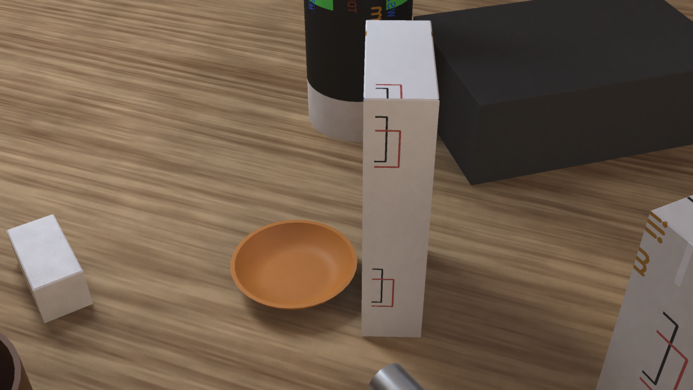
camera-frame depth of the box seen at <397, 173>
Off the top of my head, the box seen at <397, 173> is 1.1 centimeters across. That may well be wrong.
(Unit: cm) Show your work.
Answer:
Real span ≈ 3.8 cm
Edges: (363, 178), (433, 179)
Span in pixels = √((433 − 363)² + (179 − 178)²) = 70 px
Focal length ≈ 800 px
Depth = focal length × real span / span in pixels = 800 × 3.8 / 70 = 43.4 cm
